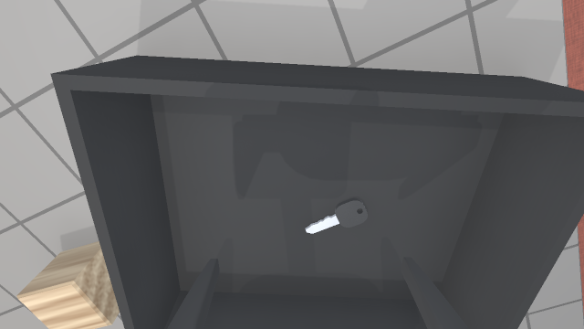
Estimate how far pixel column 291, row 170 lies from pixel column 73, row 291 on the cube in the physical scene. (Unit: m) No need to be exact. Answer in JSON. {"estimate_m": 0.14}
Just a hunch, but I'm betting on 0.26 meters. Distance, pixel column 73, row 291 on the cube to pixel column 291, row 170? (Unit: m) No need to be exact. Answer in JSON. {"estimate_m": 0.14}
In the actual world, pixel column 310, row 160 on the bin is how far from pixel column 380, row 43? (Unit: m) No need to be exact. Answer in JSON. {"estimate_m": 0.07}
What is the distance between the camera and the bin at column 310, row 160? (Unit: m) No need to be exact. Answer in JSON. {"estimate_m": 0.18}
